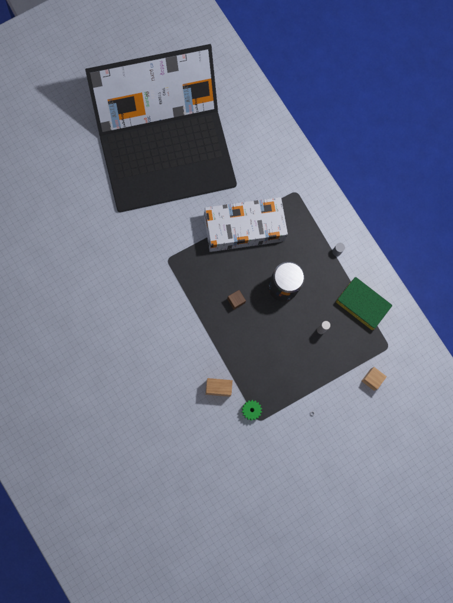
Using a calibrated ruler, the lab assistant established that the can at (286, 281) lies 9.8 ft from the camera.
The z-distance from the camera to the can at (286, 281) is 9.8 ft.
